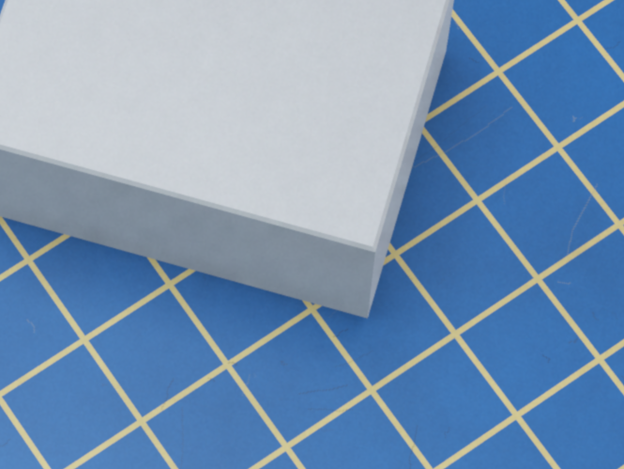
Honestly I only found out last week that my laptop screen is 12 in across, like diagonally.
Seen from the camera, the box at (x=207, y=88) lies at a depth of 22.8 in.
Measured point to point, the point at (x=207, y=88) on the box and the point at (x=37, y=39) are 1.5 in apart.
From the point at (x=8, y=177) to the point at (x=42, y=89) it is 0.9 in.
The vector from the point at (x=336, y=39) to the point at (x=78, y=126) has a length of 2.3 in.
